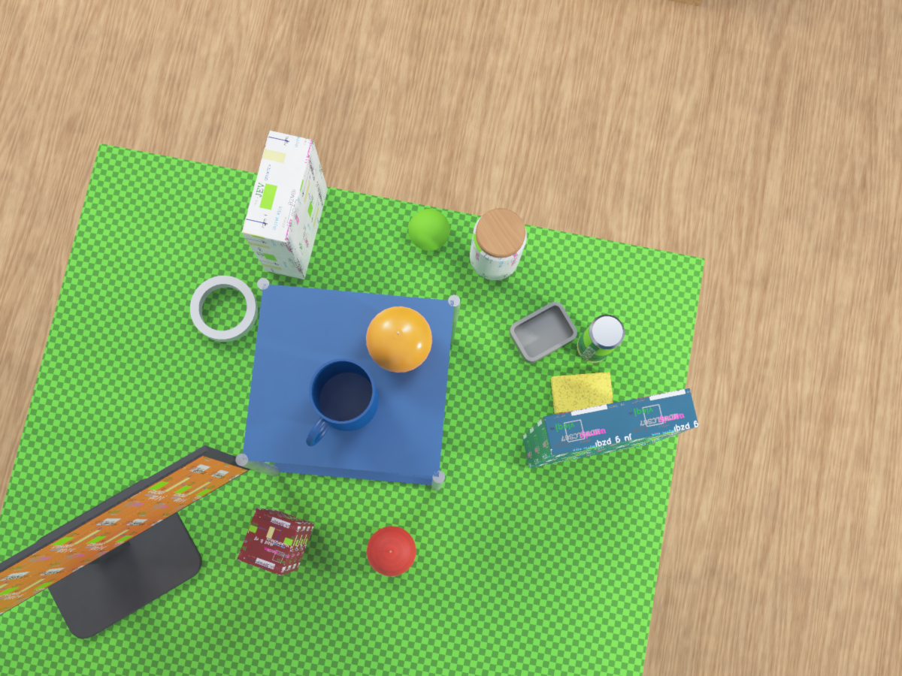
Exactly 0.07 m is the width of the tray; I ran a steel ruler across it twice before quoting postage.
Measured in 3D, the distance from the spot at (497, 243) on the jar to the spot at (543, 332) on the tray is 0.14 m.
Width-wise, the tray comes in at 0.07 m.
